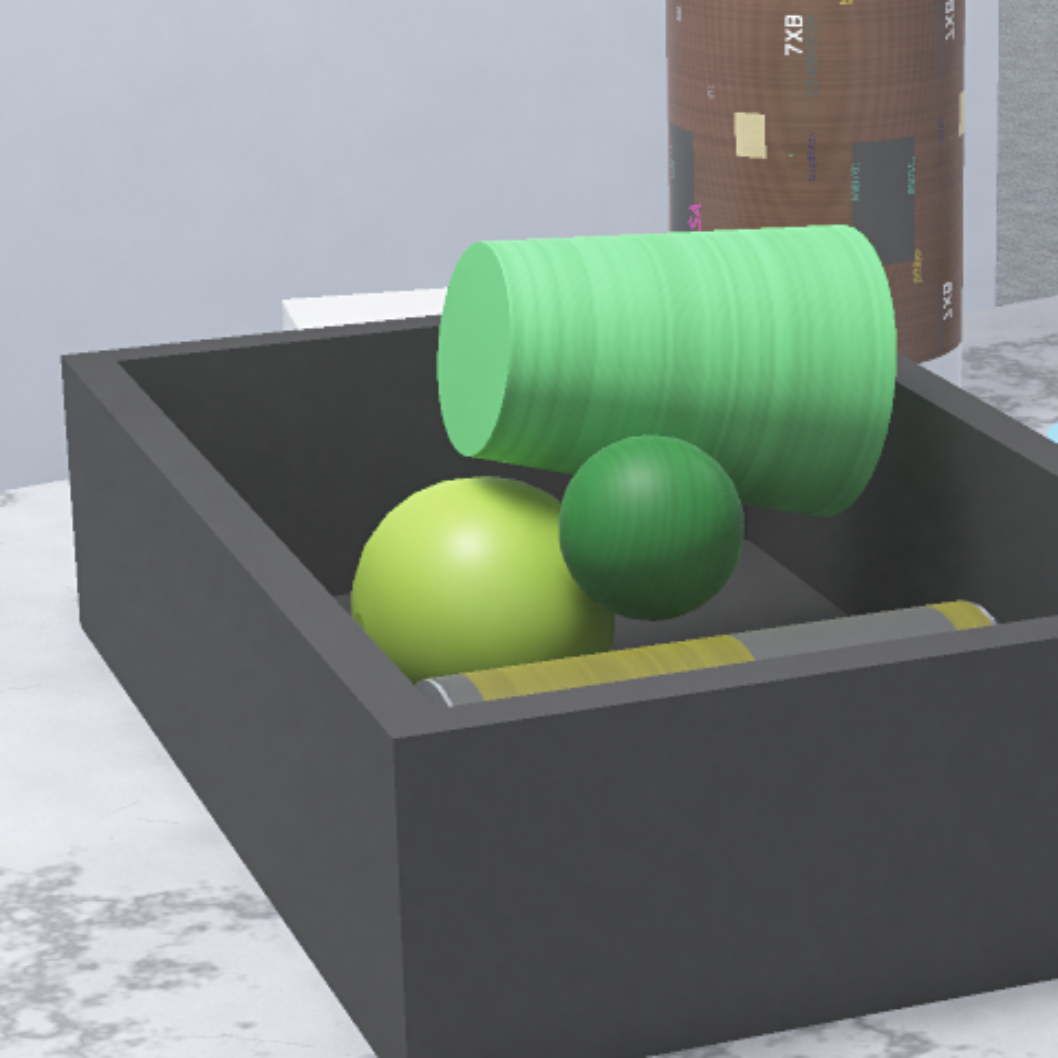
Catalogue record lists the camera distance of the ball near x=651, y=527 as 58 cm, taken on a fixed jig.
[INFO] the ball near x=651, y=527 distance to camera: 58 cm
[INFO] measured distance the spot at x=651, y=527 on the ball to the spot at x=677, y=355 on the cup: 3 cm
